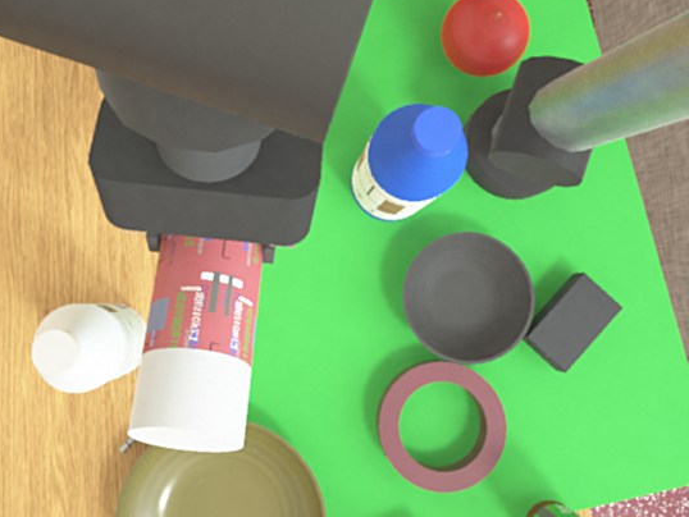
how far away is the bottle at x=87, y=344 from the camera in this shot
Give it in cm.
about 53.4 centimeters

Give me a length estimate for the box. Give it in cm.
about 7.9 centimeters

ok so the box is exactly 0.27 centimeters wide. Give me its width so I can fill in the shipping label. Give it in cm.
It looks closer to 4.9 centimeters, so I'd double-check that 0.27 centimeters.

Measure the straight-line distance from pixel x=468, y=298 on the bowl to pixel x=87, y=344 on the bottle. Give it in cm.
about 34.2 centimeters

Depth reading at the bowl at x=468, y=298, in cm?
about 69 centimeters

